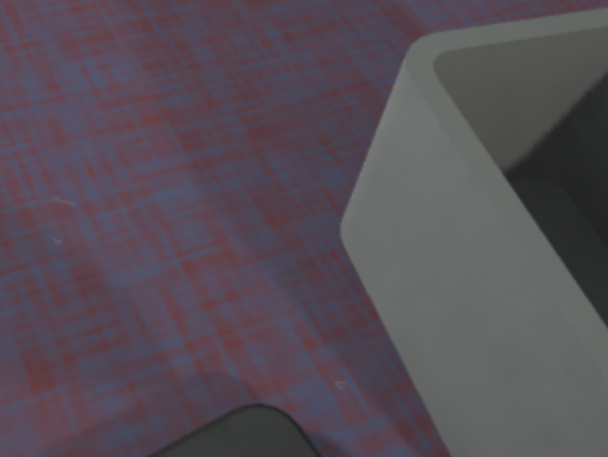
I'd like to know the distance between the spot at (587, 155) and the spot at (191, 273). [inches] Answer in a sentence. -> In the real scene, the spot at (587, 155) and the spot at (191, 273) are separated by 4.3 in, point to point.
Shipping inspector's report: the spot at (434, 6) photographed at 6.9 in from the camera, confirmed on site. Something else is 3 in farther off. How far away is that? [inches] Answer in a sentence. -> It works out to 9.9 in.
